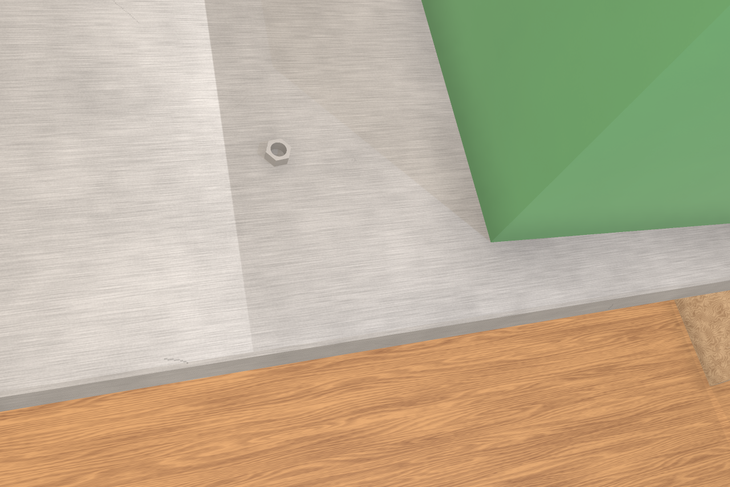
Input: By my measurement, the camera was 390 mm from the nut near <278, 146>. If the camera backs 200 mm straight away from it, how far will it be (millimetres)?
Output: It works out to 590 mm.
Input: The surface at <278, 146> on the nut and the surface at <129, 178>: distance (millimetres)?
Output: 81 mm
